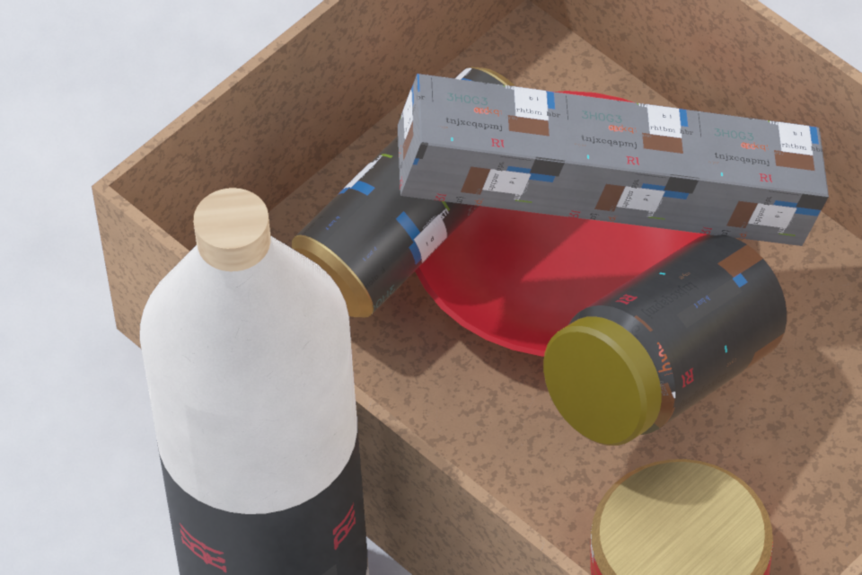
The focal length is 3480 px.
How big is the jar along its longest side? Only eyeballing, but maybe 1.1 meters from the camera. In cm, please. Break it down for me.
Distance from the camera ~ 163.3 cm
Endpoints: (557, 409), (773, 272)
Span in the image = sqrt((773 - 557)**2 + (409 - 272)**2) = 256 px
Physical span = distance from the camera * span in the image / focal length = 163.3 * 256 / 3480 = 12.0 cm
